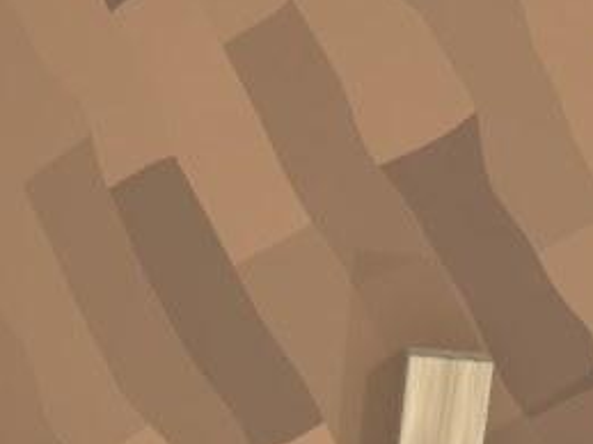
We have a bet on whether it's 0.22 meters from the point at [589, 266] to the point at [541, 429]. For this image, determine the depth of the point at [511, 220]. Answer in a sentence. Its depth is about 0.424 meters.
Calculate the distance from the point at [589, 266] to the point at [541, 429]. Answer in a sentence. That's roughly 0.112 meters.
